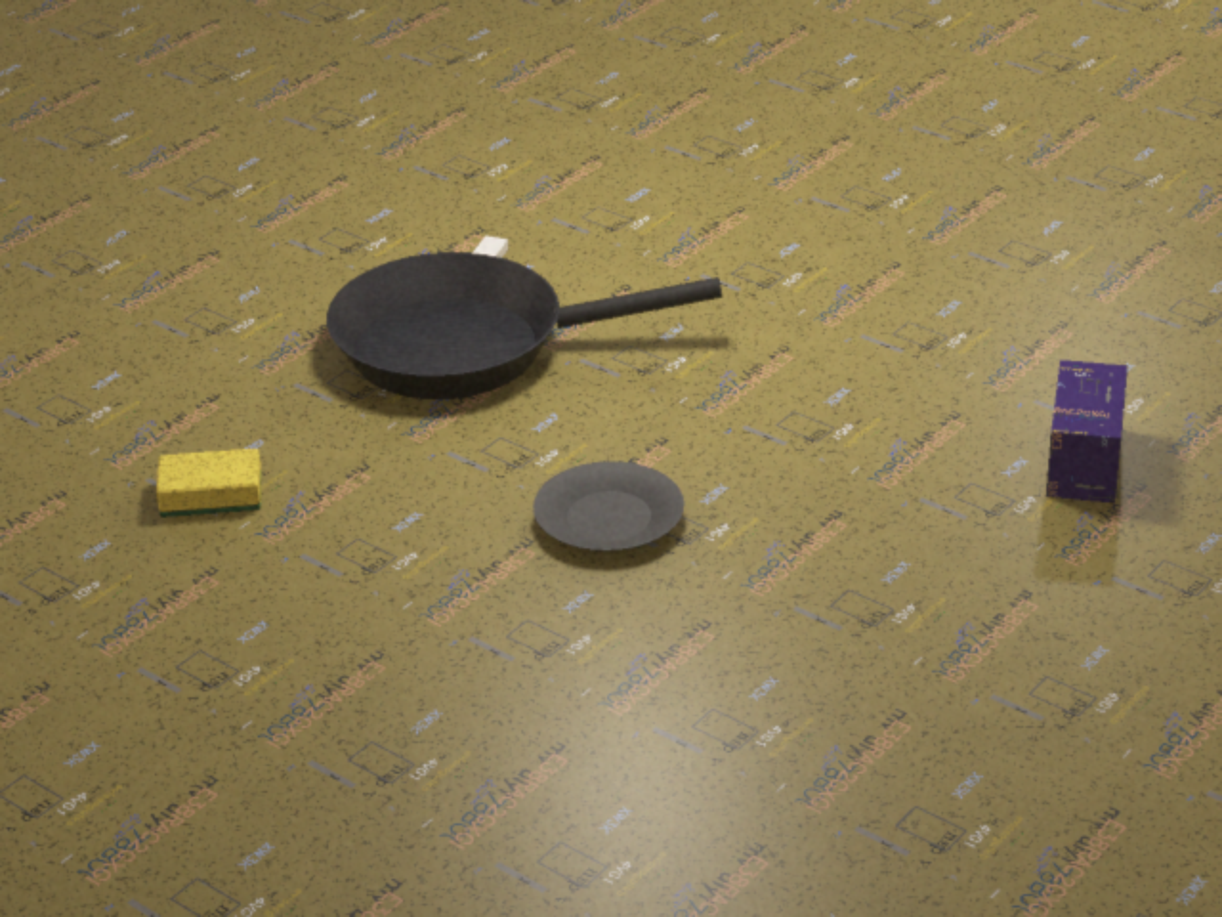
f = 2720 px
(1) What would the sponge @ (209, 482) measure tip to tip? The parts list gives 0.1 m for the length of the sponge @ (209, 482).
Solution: 0.1 m.
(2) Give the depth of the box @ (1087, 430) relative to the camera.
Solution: 2.56 m from the camera.
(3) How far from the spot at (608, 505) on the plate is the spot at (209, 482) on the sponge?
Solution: Straight line: 0.38 m.
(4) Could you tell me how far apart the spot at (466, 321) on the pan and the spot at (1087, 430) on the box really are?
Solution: It comes to 0.69 m.
